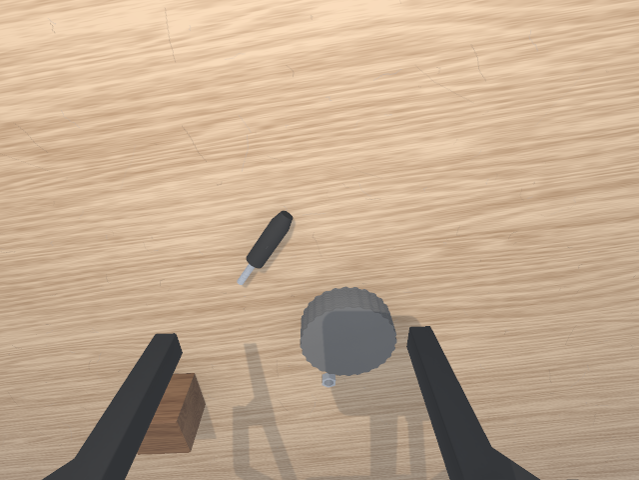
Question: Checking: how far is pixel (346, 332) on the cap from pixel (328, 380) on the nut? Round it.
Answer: 0.07 m

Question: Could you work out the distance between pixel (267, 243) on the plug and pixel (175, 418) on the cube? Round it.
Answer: 0.13 m

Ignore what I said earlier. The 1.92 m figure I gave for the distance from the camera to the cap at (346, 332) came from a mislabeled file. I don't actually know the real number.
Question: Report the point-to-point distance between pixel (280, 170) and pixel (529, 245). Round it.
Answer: 0.15 m

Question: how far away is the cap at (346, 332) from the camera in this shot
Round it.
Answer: 0.19 m

